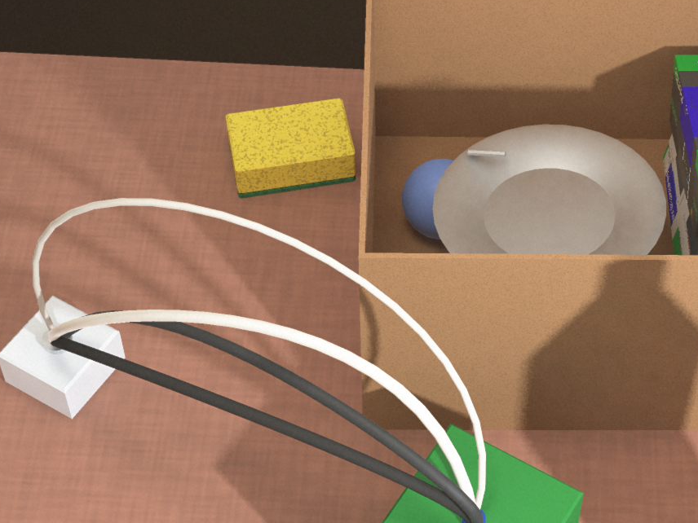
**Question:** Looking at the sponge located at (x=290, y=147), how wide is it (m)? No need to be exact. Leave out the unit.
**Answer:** 0.1

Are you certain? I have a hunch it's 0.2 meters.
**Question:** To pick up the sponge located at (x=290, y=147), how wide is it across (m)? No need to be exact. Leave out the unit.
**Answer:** 0.1

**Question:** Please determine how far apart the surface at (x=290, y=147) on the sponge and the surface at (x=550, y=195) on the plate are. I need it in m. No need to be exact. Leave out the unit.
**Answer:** 0.2

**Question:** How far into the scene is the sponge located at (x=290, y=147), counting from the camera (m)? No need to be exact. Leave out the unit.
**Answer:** 1.4

